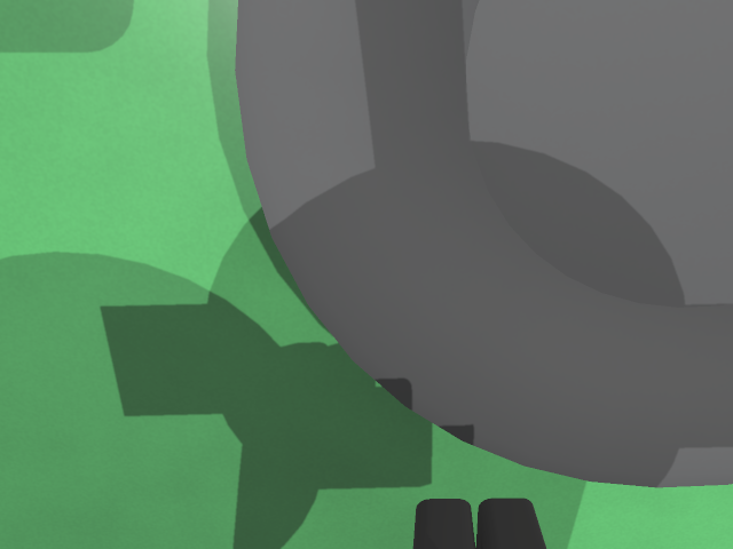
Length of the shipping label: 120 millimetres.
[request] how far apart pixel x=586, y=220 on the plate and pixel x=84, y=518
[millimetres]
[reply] 121 millimetres
